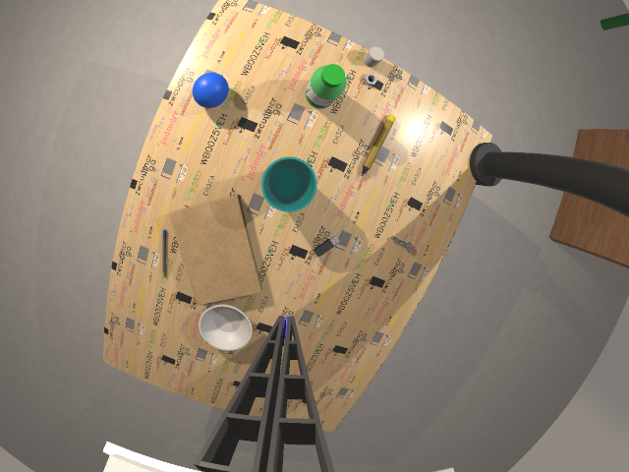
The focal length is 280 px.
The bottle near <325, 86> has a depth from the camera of 13 inches.
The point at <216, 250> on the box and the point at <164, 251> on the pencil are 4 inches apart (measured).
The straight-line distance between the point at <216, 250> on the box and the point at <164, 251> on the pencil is 4 inches.
